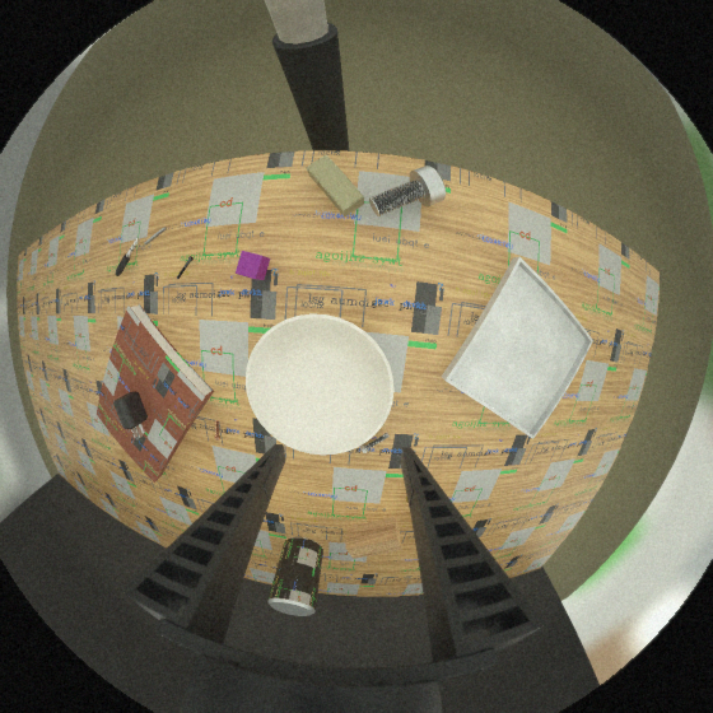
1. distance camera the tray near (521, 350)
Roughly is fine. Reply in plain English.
The z-distance from the camera to the tray near (521, 350) is 24cm.
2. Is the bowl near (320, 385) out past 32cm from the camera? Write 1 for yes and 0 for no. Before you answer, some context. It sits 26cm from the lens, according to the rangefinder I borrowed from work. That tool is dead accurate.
0
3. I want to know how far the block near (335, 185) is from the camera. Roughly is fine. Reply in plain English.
The depth of the block near (335, 185) is 19cm.
